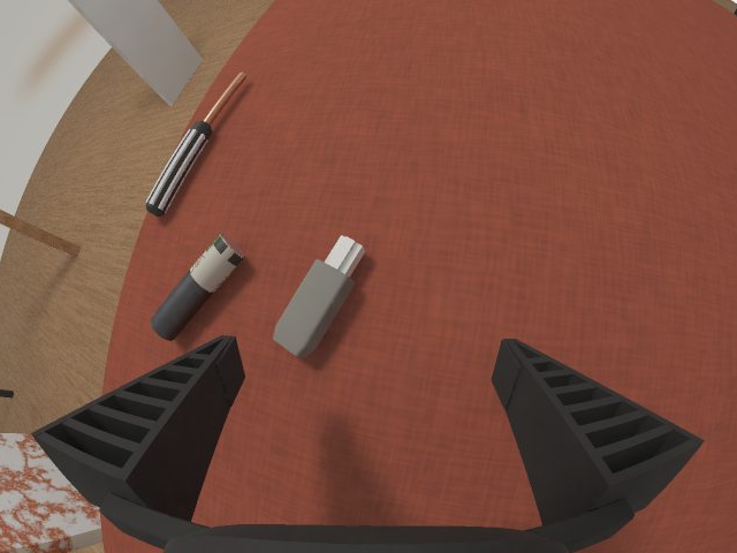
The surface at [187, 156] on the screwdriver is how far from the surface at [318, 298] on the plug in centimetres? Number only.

14.8

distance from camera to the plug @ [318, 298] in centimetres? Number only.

13.4

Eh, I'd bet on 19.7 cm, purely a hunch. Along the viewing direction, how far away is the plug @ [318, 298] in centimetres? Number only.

13.4

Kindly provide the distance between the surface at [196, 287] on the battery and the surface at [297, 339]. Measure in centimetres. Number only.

6.4

